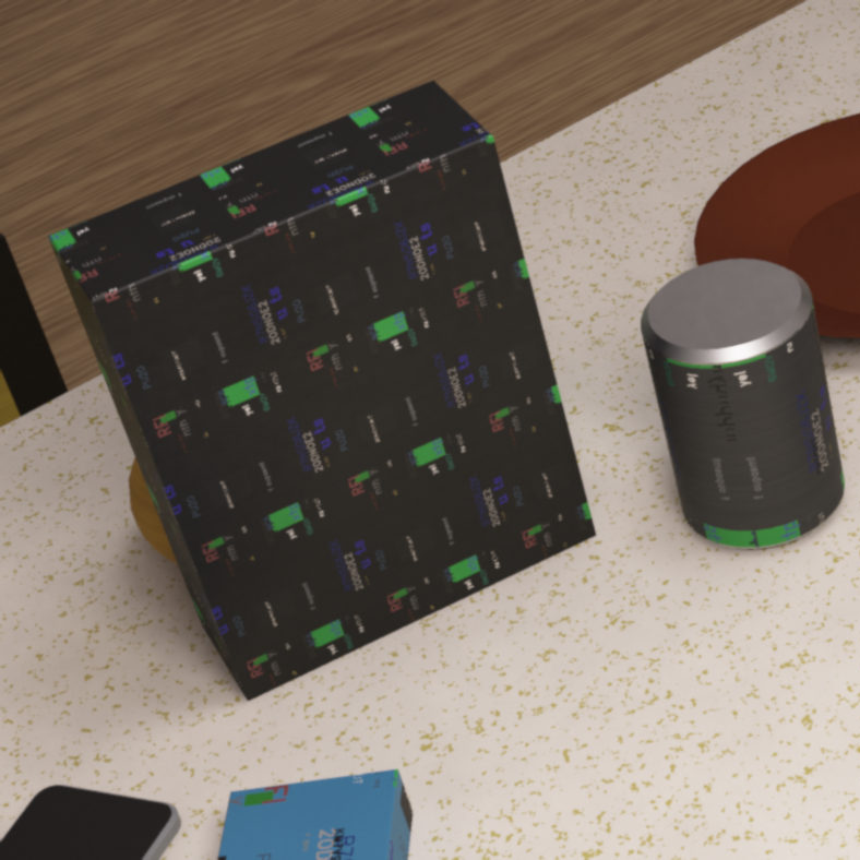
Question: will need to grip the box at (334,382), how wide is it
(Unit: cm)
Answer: 17.5

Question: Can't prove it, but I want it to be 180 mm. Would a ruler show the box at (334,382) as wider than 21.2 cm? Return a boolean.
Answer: false

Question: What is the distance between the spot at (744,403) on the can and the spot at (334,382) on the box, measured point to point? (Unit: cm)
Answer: 16.9

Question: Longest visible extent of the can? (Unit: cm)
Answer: 12.6

